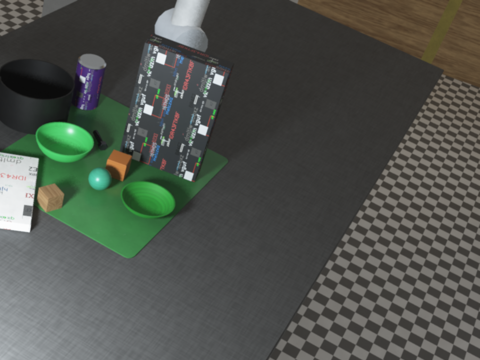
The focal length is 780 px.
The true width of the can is 6 centimeters.
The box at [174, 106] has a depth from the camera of 167 centimeters.
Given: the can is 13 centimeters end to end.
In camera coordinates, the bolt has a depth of 173 centimeters.
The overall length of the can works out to 13 centimeters.
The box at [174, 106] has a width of 18 centimeters.
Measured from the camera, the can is 179 centimeters away.
